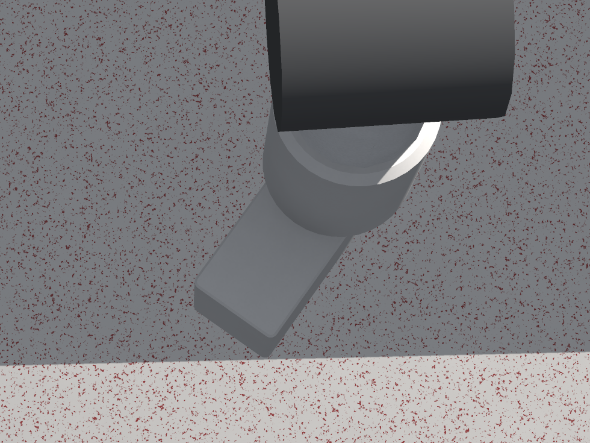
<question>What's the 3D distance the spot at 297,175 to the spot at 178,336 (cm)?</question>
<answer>104.6 cm</answer>
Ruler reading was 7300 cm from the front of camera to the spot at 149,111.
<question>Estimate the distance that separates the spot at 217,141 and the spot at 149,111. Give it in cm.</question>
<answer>6.6 cm</answer>
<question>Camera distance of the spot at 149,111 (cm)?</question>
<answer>It looks closer to 162.2 cm, so I'd double-check that 7300 cm.</answer>
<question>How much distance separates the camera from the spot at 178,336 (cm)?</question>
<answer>158.5 cm</answer>
